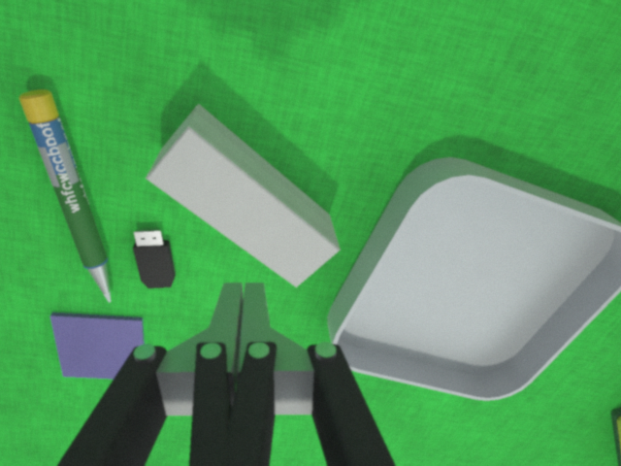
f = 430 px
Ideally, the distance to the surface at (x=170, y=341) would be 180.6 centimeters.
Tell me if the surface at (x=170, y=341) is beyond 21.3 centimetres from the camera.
Yes
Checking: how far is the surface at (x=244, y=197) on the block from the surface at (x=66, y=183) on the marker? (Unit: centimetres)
Going straight from the surface at (x=244, y=197) on the block to the surface at (x=66, y=183) on the marker covers 8.9 centimetres.
